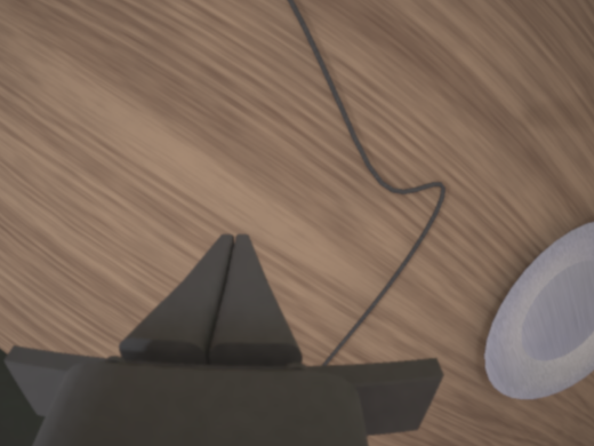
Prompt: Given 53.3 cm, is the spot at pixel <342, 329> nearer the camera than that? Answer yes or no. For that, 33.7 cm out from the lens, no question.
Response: Yes

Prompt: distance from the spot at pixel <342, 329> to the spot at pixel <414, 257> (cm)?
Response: 9.3

